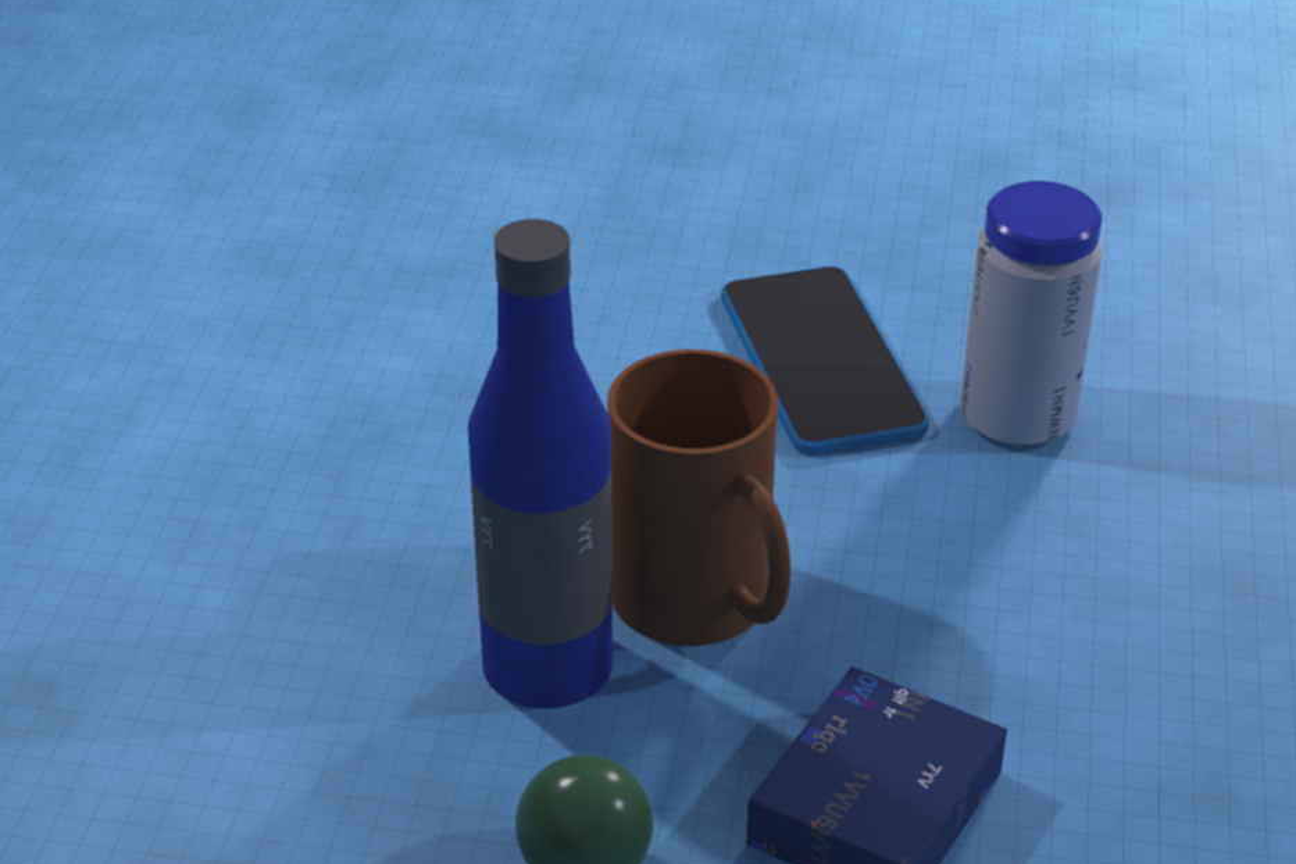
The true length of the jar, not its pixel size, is 13.3 centimetres.
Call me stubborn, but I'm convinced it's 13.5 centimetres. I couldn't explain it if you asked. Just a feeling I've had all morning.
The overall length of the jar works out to 13.3 centimetres.
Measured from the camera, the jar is 113.8 centimetres away.
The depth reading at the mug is 102.9 centimetres.
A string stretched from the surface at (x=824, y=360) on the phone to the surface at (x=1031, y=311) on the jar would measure 13.9 centimetres.
